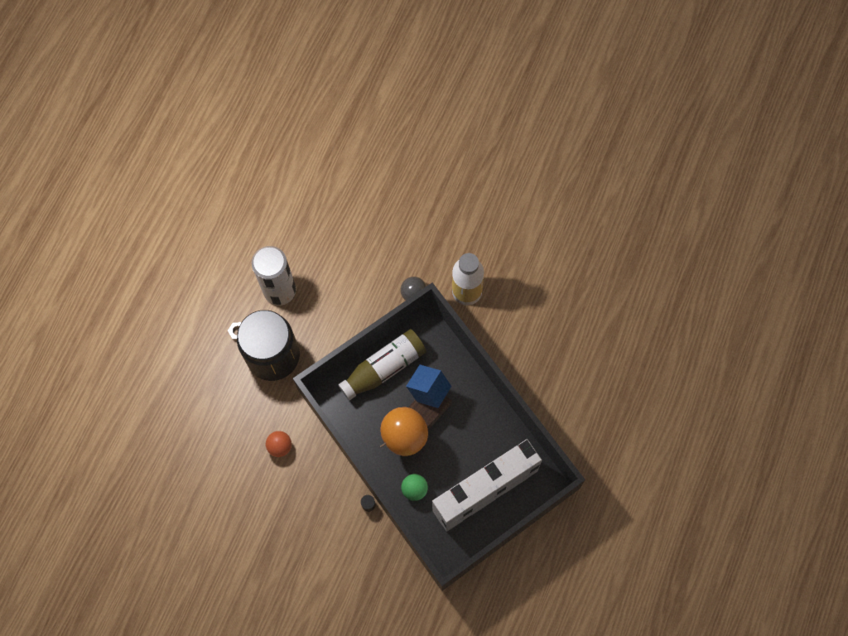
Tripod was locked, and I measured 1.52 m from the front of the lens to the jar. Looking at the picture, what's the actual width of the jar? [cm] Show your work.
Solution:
Distance ≈ 152.0 cm (from the question)
Opposite edges: (243, 357), (292, 333)
Size in the image = √((292 − 243)² + (357 − 333)²) = 55 px
Focal length ≈ 1230 px
Real size = distance × size in the image / focal length = 152.0 × 55 / 1230 = 6.8 cm
